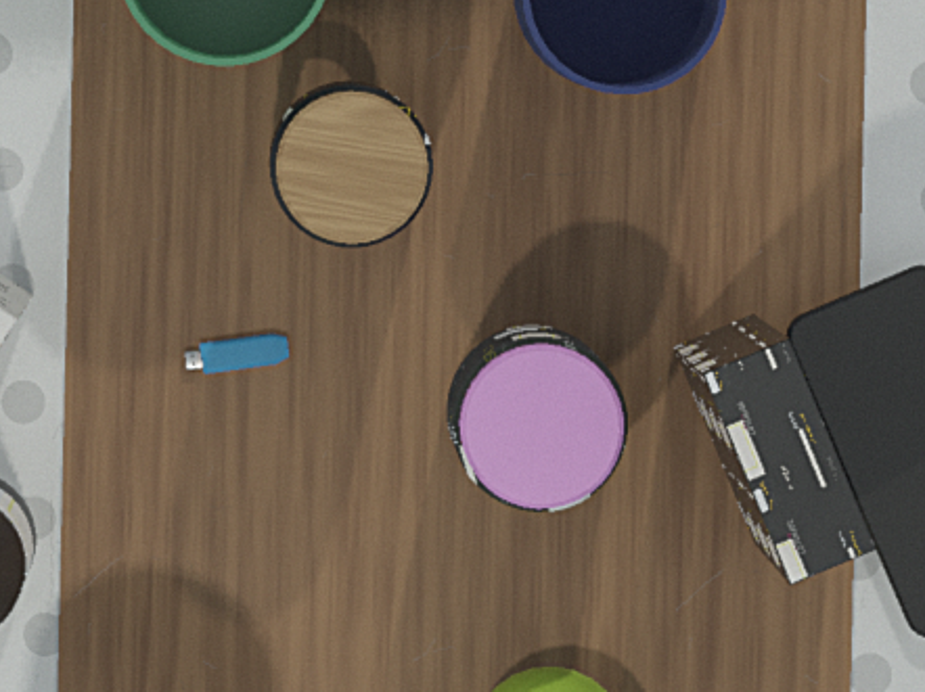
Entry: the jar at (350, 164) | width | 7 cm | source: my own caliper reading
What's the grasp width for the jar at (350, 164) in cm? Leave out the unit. 7
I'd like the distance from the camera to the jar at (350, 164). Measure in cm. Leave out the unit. 266
